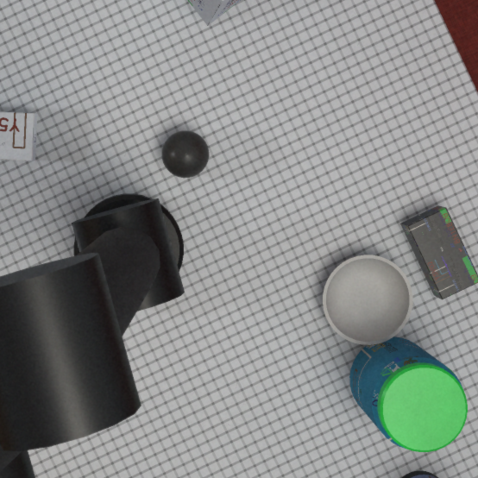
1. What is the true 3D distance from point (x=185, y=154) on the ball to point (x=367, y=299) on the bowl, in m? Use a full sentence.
A string stretched from point (x=185, y=154) on the ball to point (x=367, y=299) on the bowl would measure 0.219 m.
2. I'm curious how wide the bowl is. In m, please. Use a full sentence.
Width-wise, the bowl comes in at 0.079 m.
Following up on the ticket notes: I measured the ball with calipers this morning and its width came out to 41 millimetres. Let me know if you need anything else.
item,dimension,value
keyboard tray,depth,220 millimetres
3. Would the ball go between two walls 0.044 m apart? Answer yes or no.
Yes.
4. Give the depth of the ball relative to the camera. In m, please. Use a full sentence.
In camera coordinates, the ball has a depth of 1.124 m.
